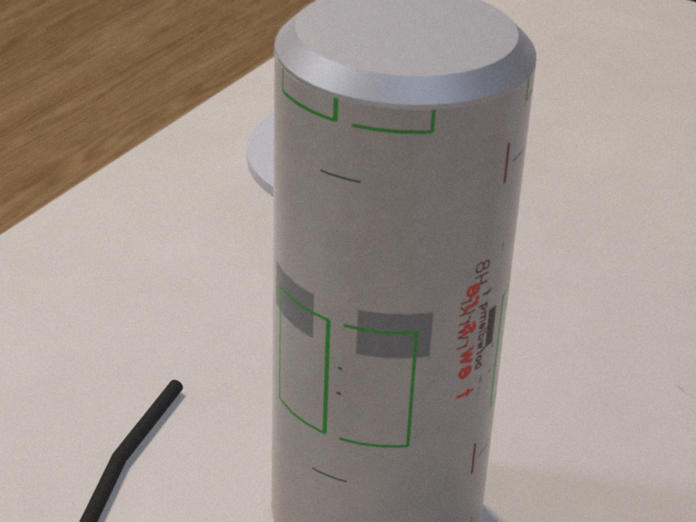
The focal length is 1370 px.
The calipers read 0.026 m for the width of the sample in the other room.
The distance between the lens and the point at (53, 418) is 0.378 m.
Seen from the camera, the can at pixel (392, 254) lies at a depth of 0.275 m.
